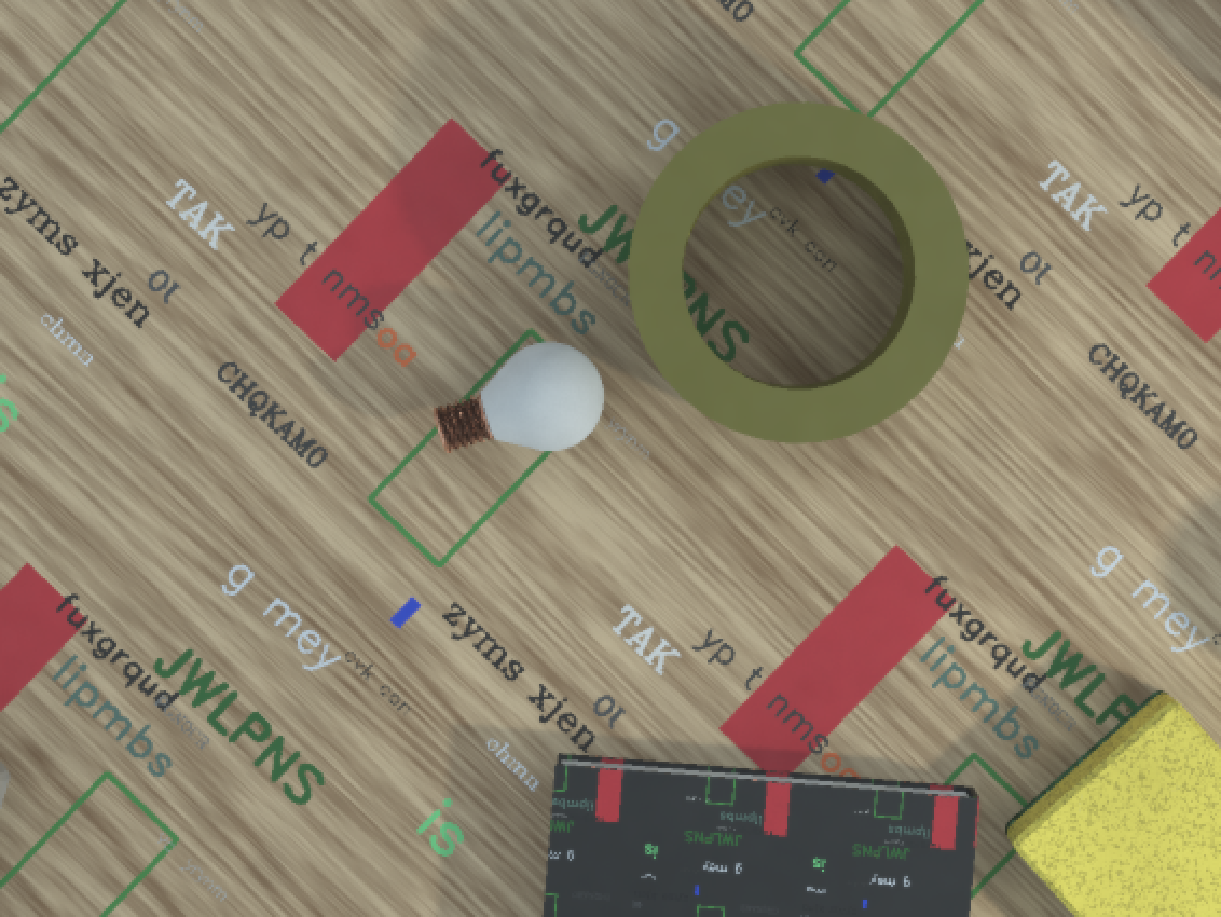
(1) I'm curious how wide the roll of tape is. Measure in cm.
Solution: Roughly 11 cm.
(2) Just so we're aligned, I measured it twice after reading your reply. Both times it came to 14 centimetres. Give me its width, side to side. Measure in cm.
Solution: 14 cm.
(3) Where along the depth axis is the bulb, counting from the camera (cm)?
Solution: Roughly 108.9 cm.
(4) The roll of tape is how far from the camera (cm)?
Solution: Roughly 107.1 cm.
